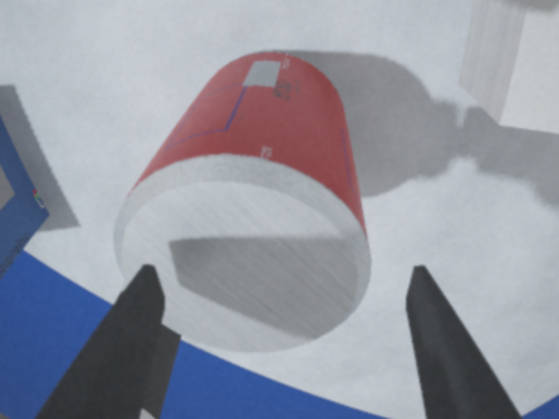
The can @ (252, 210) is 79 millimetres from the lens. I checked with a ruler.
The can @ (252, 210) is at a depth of 79 millimetres.
